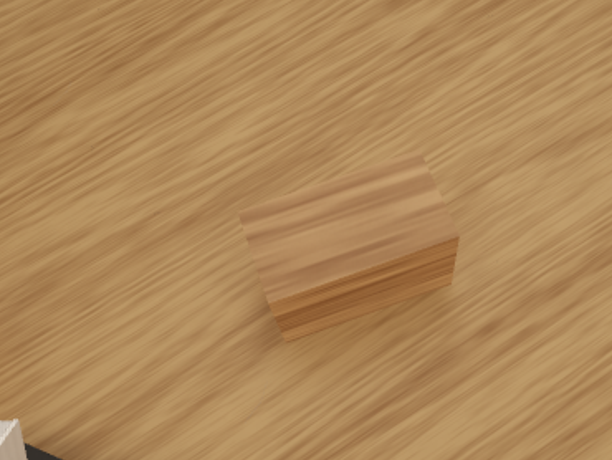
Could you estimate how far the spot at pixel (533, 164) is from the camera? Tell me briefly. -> Estimated at 26.9 centimetres.
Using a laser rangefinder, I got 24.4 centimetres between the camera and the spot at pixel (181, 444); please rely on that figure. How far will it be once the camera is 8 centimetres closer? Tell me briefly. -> It works out to 16.4 centimetres.
